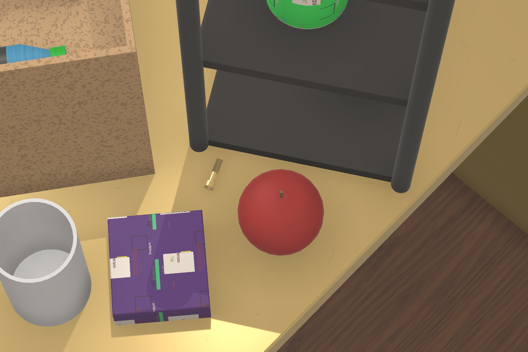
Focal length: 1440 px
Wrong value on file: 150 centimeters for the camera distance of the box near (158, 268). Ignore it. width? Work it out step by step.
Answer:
Depth ≈ 118.9 cm
Endpoints: (110, 271), (206, 263)
Apparent size = sqrt((206 - 110)^2 + (271 - 263)^2) = 96 px
Real size = depth * apparent size / focal length = 118.9 * 96 / 1440 = 7.9 cm
